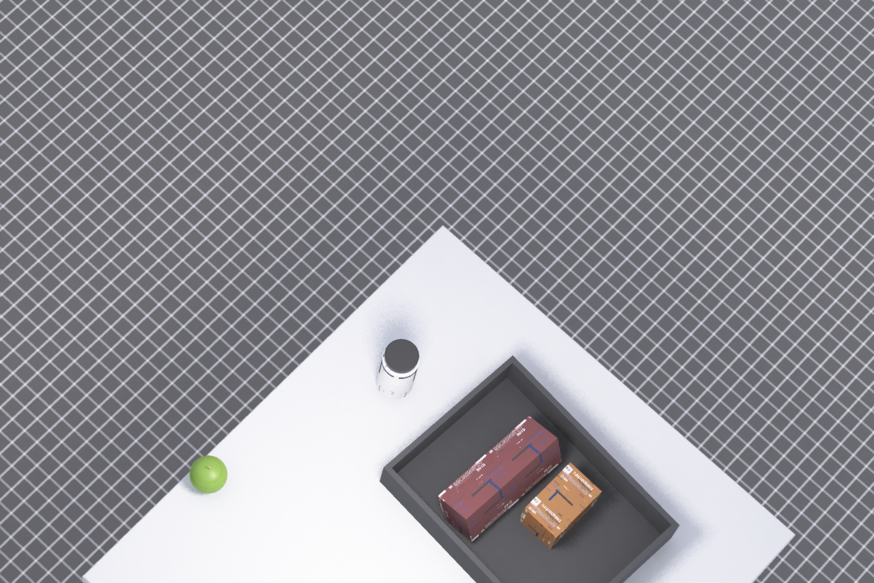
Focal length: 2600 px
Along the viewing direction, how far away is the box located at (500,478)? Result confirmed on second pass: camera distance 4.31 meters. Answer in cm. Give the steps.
Distance = 431.0 cm (from the question)
So the depth is 431.0 cm.
